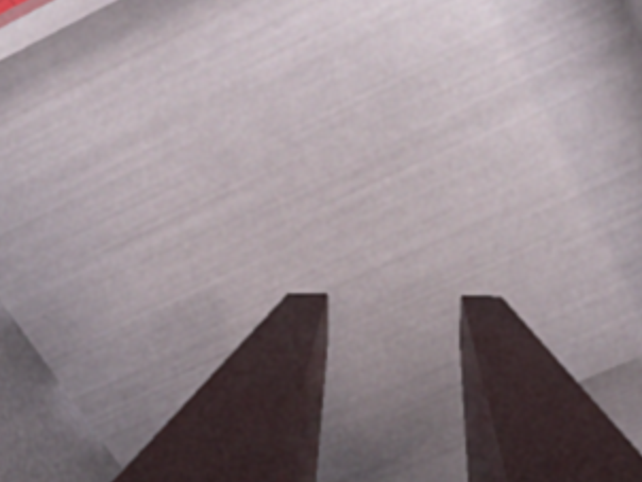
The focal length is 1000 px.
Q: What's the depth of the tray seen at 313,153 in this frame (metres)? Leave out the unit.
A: 0.169
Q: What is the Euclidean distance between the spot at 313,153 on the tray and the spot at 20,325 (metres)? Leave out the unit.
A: 0.063
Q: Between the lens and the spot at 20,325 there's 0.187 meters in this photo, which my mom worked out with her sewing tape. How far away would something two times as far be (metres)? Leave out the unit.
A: 0.374
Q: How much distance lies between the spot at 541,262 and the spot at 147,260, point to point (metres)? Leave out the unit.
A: 0.069
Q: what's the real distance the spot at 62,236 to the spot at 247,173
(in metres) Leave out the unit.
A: 0.035
